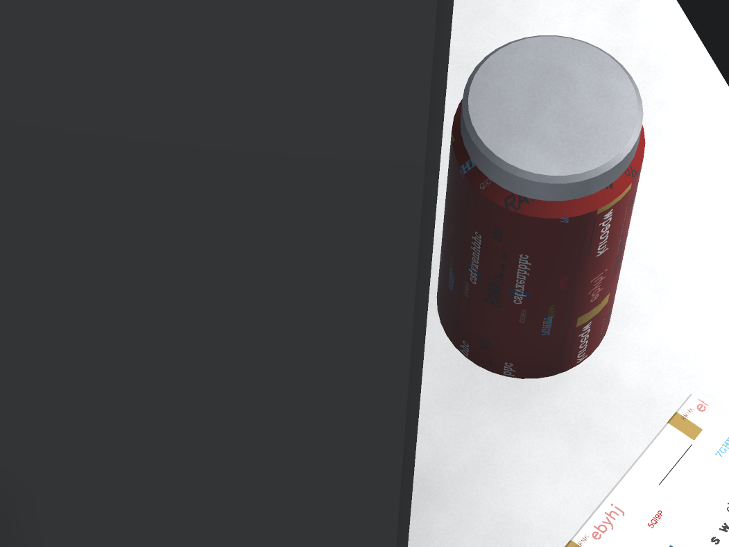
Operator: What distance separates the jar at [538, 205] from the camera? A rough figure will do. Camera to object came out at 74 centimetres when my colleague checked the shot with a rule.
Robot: The stated value is 74 centimetres.
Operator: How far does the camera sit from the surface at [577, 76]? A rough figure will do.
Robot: That's 75 centimetres.
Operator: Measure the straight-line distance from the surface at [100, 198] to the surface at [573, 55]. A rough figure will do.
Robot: It comes to 30 centimetres.
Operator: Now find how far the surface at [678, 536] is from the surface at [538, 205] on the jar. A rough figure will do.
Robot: Straight line: 10 centimetres.
